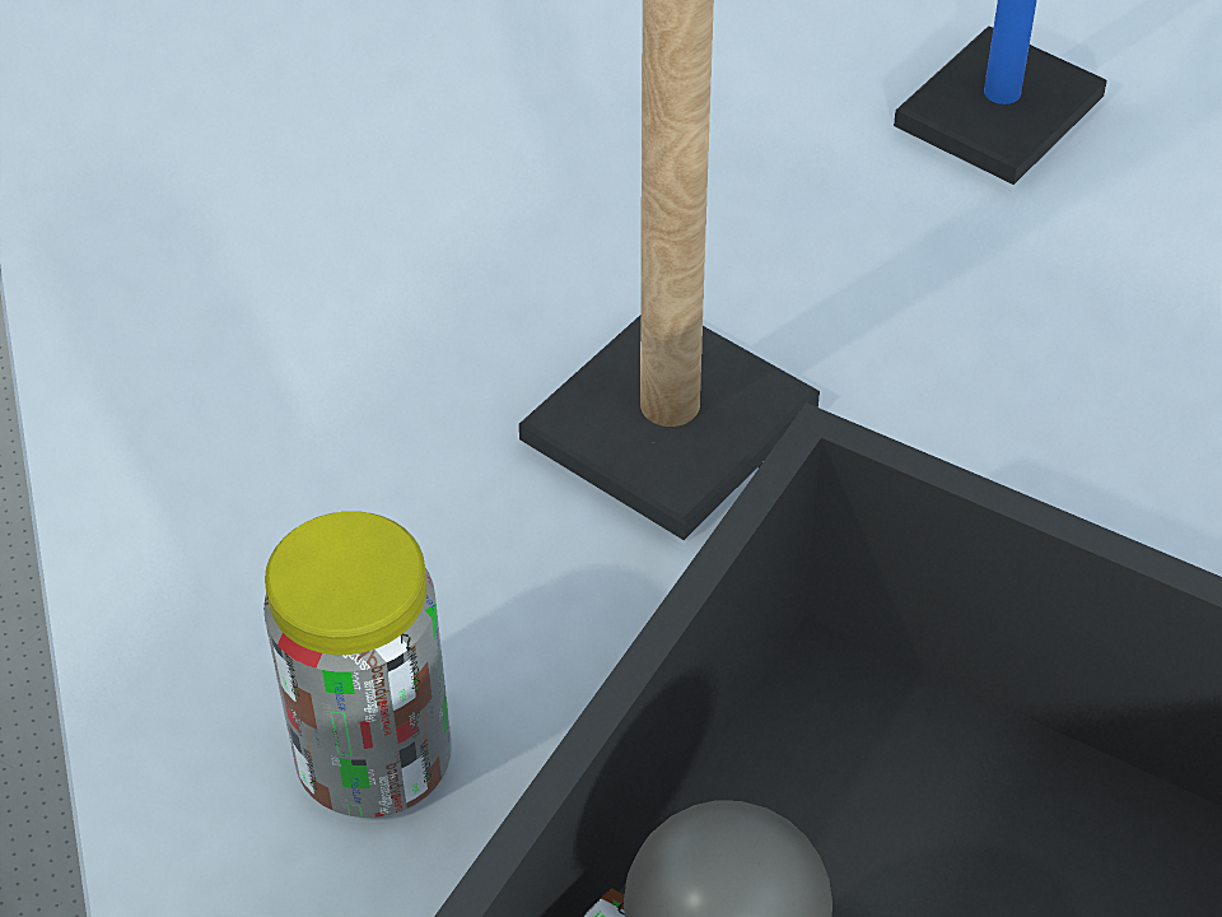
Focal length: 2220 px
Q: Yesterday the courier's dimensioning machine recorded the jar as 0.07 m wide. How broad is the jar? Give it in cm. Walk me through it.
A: Actual size ≈ 7.0 cm (given)
There's nothing to calculate: the width is 7.0 cm.
